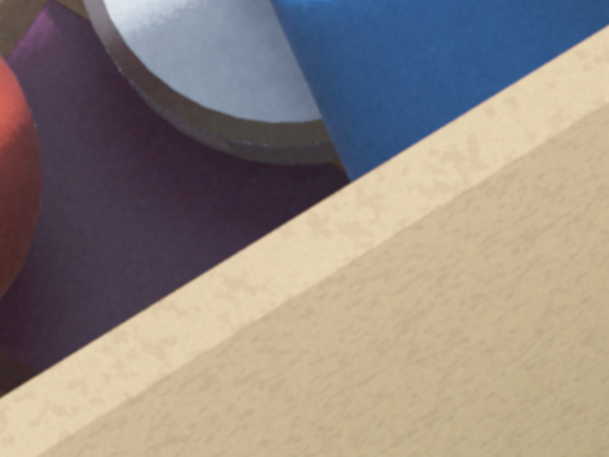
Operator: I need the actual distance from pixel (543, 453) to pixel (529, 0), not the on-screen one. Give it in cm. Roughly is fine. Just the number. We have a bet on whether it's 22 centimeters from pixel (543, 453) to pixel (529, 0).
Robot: 10
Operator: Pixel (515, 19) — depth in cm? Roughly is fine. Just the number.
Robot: 66
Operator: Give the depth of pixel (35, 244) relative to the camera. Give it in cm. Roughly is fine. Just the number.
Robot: 74
